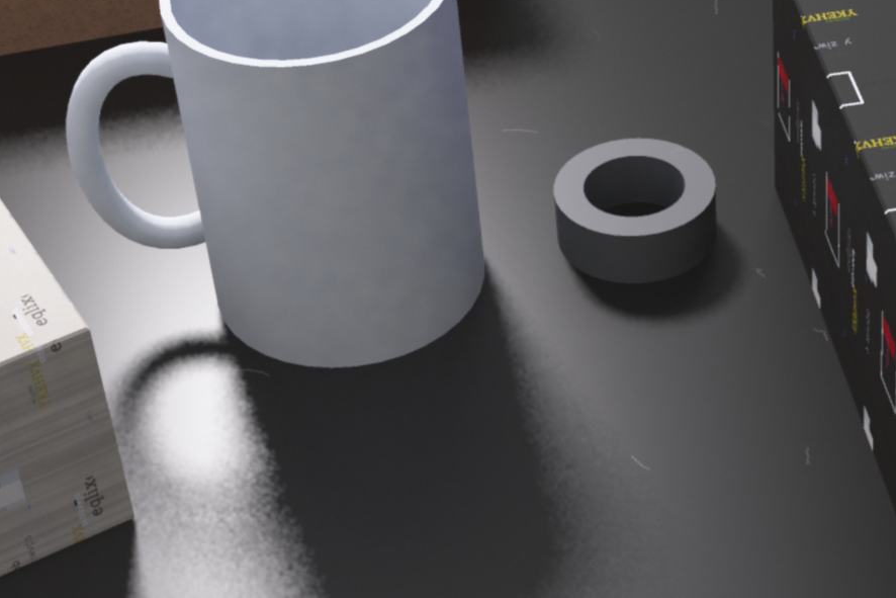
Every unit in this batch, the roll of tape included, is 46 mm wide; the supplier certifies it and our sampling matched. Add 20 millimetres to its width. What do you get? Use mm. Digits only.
66
